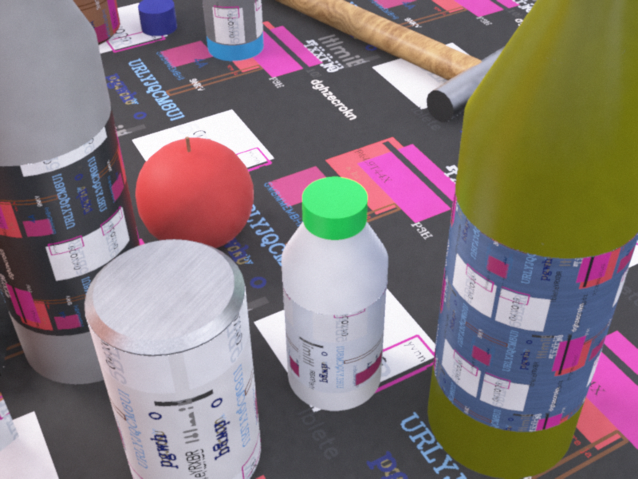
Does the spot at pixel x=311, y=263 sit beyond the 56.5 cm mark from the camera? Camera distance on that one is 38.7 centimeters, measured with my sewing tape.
No.
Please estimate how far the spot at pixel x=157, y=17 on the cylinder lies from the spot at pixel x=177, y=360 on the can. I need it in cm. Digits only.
49
